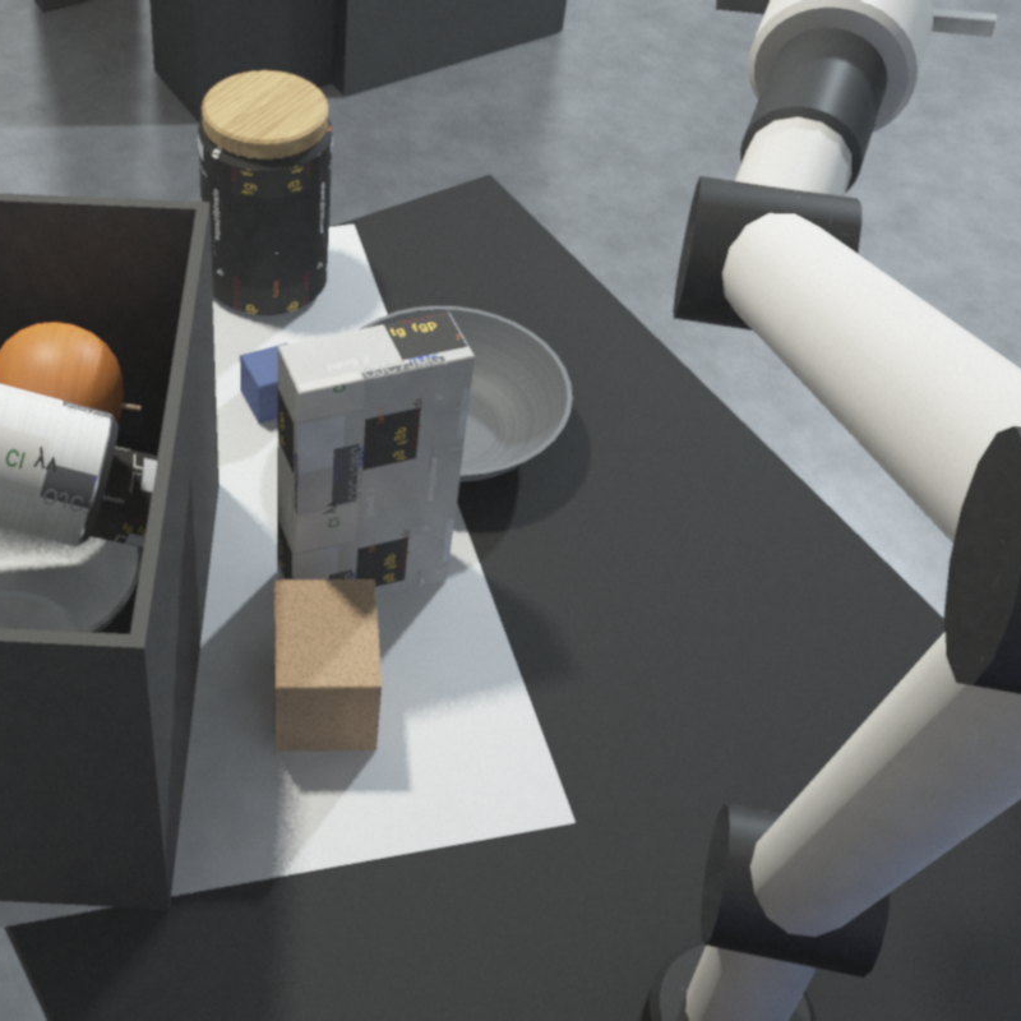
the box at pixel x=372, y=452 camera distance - 34.4 inches
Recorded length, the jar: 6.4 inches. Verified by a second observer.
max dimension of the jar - 6.4 inches
